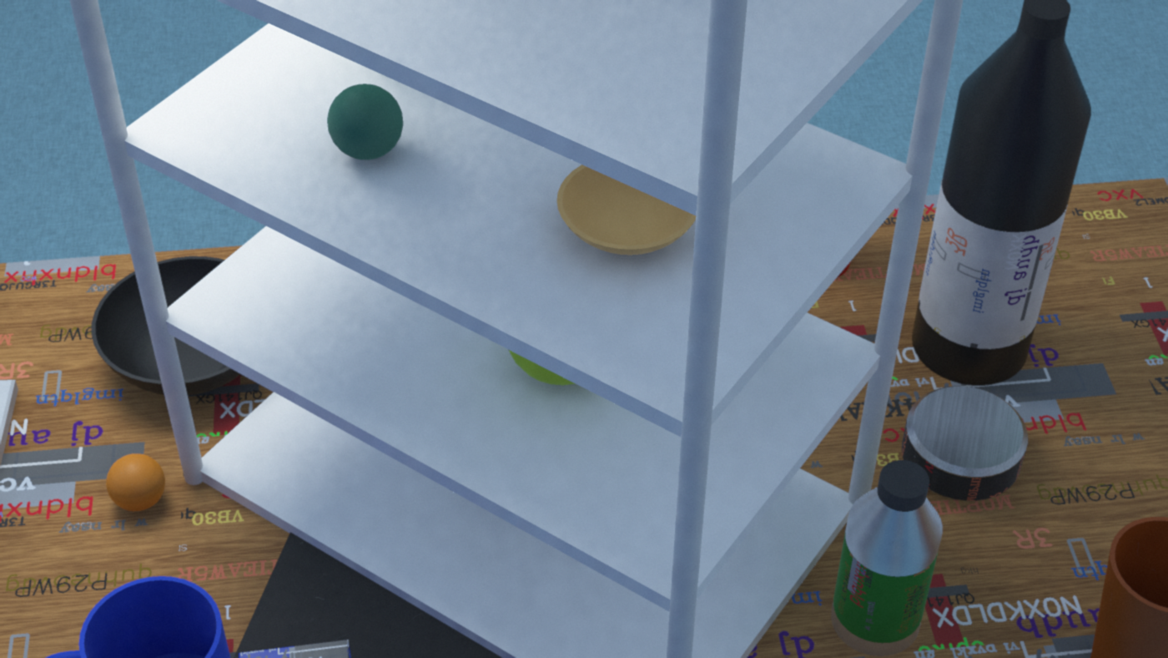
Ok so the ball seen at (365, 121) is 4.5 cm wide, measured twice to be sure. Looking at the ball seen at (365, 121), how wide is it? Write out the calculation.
Physical size = 4.5 cm (given)
So the width is 4.5 cm.
